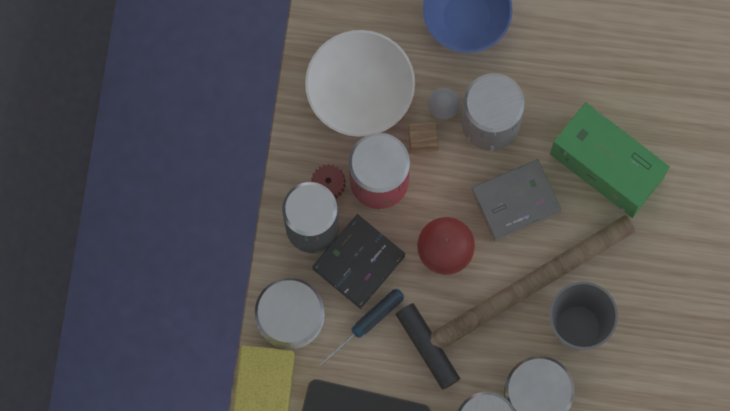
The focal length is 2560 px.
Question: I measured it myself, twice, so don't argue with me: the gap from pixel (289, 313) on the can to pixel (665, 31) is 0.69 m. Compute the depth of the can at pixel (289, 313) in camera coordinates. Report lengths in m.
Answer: 3.61 m

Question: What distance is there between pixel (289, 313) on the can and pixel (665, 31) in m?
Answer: 0.69 m

